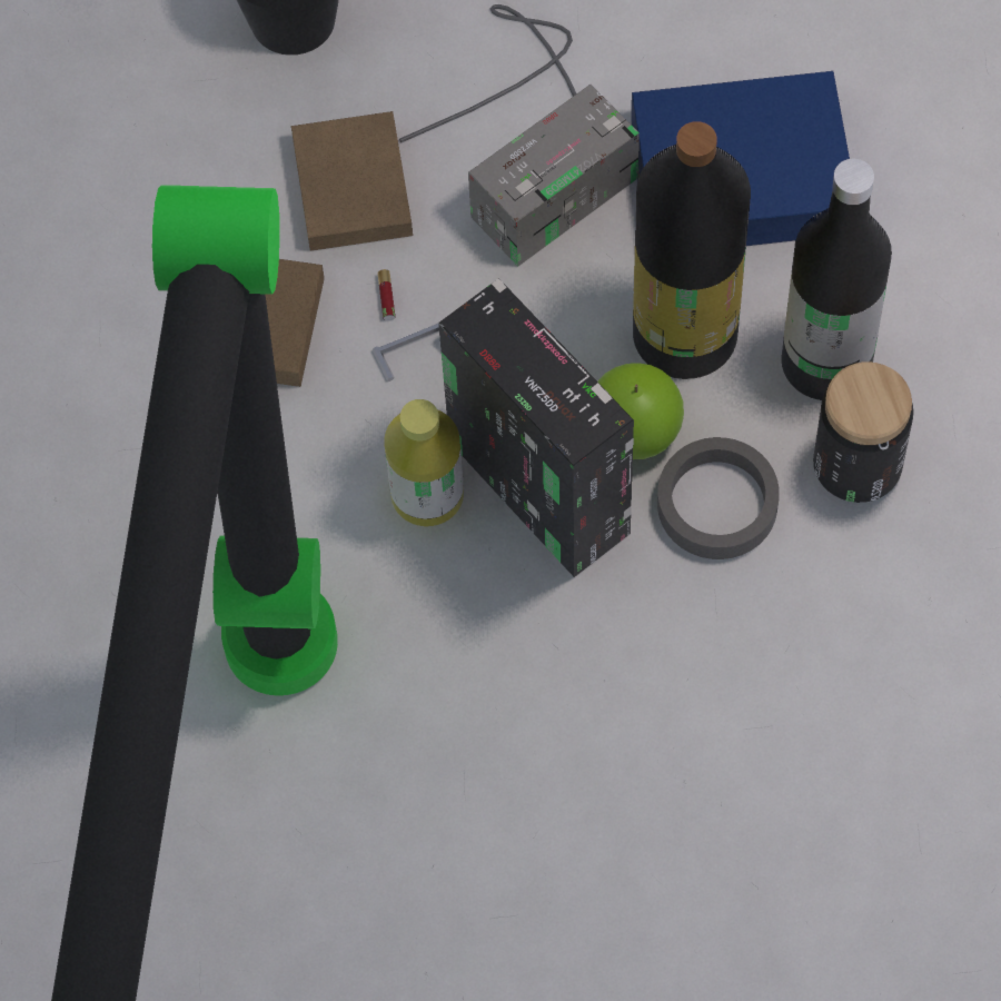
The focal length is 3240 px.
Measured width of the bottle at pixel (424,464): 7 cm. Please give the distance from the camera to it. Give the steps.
Physical span ≈ 7.0 cm (your figure)
Edge pixels: (387, 466), (460, 459)
Span in pixels = √((460 − 387)² + (466 − 459)²) = 73 px
Depth = focal length × physical span / span in pixels = 3240 × 7.0 / 73 = 310.7 cm
